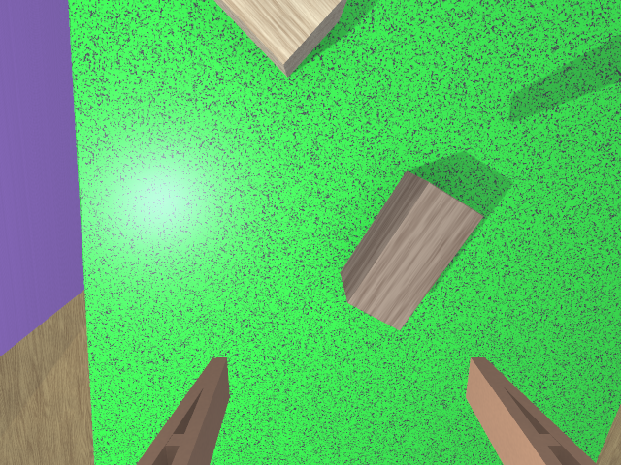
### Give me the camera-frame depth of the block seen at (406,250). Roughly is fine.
Roughly 27 cm.

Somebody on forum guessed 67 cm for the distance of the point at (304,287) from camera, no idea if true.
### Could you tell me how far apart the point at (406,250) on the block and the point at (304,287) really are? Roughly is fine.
Roughly 11 cm.

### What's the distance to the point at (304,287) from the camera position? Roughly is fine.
Roughly 35 cm.

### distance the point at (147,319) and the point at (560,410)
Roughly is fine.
Roughly 42 cm.

